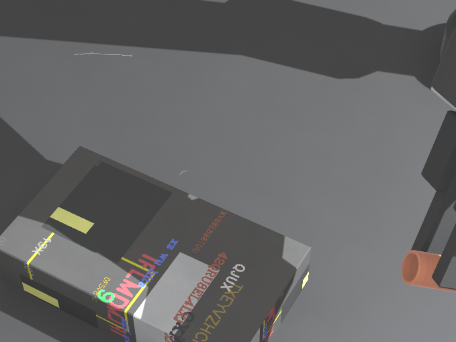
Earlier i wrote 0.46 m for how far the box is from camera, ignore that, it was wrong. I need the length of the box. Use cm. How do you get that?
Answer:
Distance from the camera ≈ 63.1 cm
Endpoints: (31, 200), (279, 325)
Apparent span = √((279 − 31)² + (325 − 200)²) = 278 px
Focal length ≈ 990 px
Actual span = distance from the camera × apparent span / focal length = 63.1 × 278 / 990 = 17.7 cm
